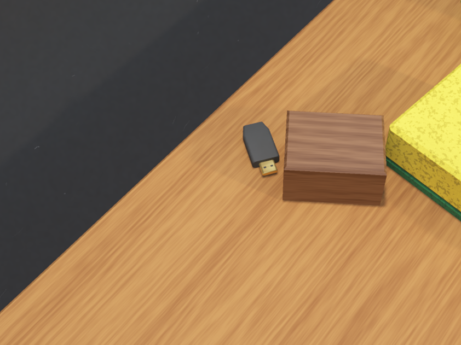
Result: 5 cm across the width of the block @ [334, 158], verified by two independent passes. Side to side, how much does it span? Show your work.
Actual size = 5.0 cm (given)
Answer: 5.0 cm
